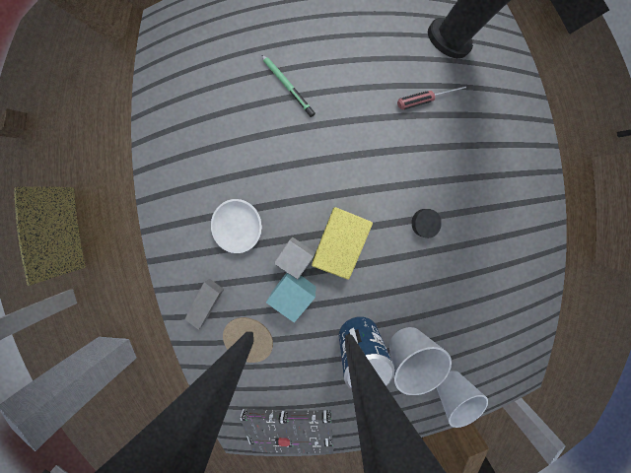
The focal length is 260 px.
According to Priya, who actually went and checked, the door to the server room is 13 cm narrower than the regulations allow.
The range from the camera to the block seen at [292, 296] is 34.8 cm.
